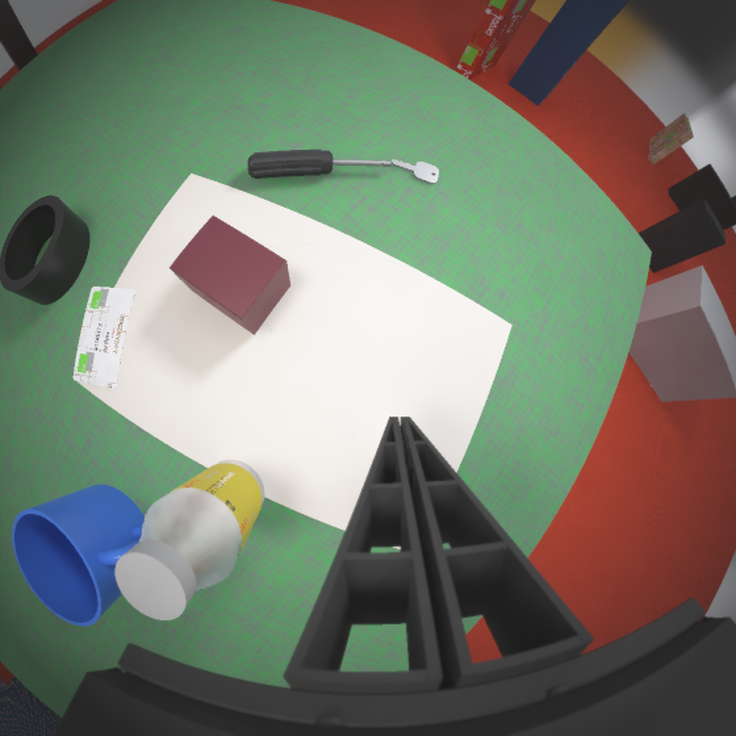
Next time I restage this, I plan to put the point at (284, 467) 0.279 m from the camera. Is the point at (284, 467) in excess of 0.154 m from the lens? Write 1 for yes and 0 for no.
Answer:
1
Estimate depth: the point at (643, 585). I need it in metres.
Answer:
It's about 1.068 m away.
